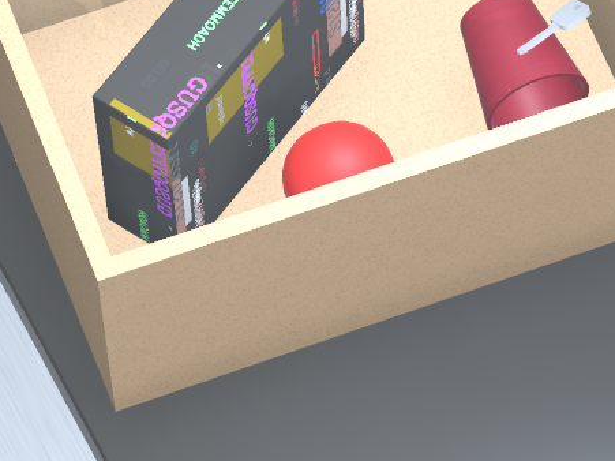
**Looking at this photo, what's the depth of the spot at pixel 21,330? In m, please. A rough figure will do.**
4.1 m

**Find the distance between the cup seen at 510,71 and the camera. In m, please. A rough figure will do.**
3.3 m

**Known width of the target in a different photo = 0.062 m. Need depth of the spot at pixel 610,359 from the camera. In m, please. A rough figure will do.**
3.3 m

